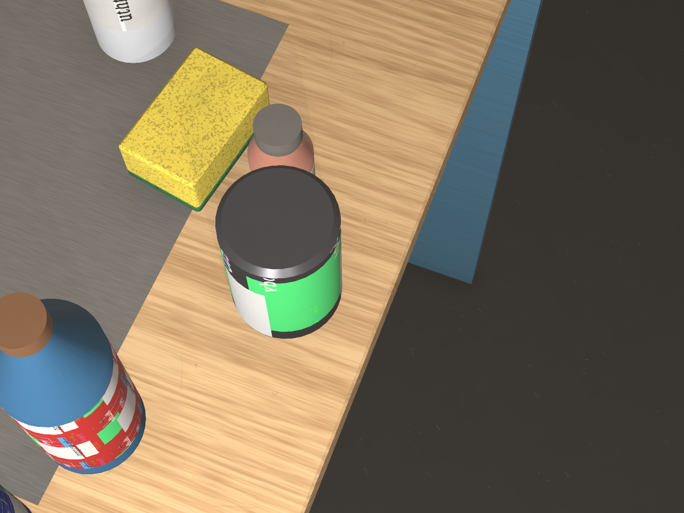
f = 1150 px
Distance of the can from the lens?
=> approximately 26 inches
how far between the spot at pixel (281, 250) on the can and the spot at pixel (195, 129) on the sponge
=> approximately 6 inches
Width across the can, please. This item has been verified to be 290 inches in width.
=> Roughly 3 inches. The 290 inches figure must have the wrong number or unit.
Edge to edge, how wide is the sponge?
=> approximately 3 inches
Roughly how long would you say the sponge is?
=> approximately 4 inches
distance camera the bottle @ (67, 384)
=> approximately 24 inches
